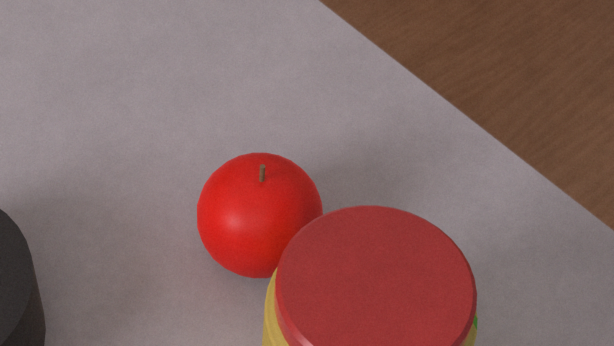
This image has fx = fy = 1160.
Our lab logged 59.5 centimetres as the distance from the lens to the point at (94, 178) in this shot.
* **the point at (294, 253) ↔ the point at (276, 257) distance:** 7.4 centimetres.
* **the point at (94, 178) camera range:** 59.5 centimetres.
